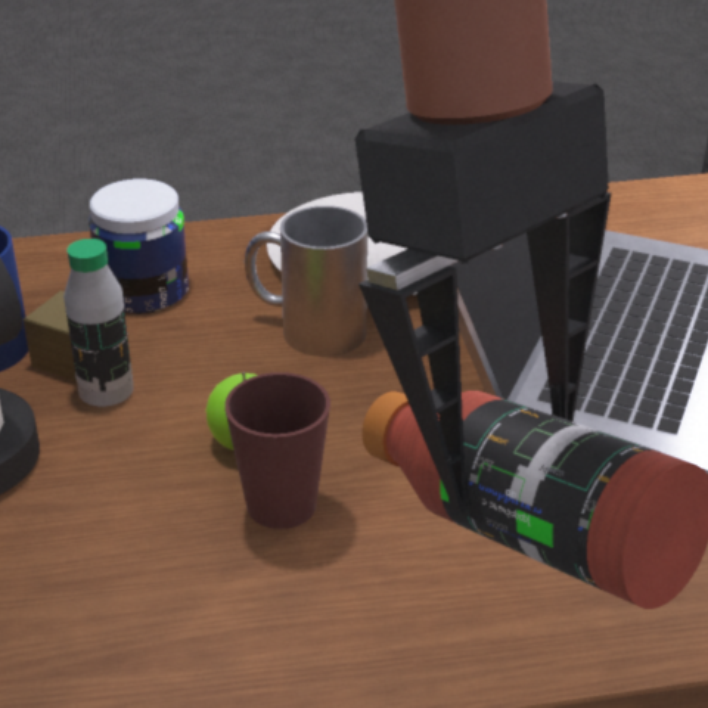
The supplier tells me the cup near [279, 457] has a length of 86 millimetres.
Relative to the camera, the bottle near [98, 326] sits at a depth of 743 millimetres.
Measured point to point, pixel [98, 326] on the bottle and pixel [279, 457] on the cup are 167 millimetres apart.
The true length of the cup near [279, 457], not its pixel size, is 86 millimetres.
